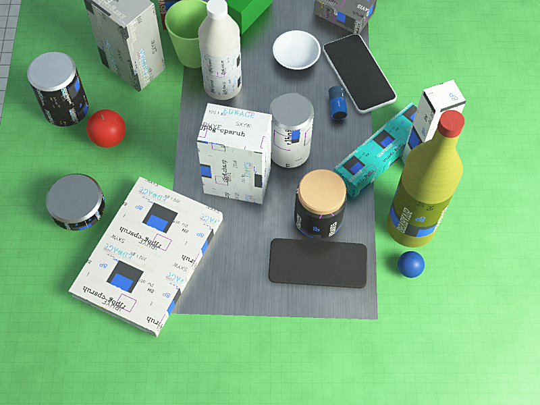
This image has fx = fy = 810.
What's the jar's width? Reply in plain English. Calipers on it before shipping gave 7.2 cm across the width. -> The jar measures 7.2 cm across.
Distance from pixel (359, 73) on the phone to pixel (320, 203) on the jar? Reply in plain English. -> The 3D distance between pixel (320, 203) on the jar and pixel (359, 73) on the phone comes to 31 cm.
